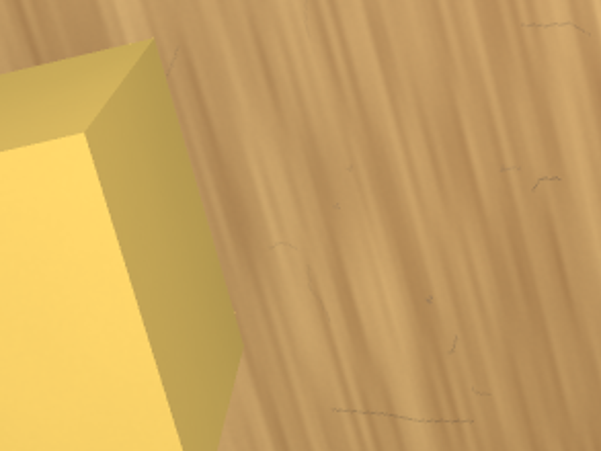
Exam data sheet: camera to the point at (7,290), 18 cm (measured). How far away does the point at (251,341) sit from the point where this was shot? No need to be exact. 23 cm
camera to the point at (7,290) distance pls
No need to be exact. 18 cm
